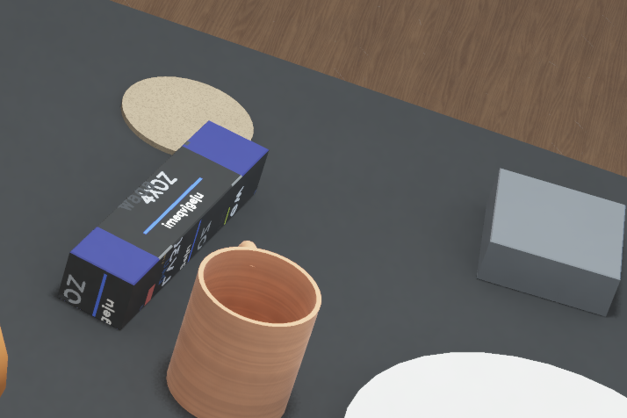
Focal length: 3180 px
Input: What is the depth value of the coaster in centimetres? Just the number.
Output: 222
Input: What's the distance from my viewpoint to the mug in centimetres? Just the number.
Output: 191
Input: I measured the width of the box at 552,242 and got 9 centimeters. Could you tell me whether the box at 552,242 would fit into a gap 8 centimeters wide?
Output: no
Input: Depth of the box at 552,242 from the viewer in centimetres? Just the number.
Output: 202
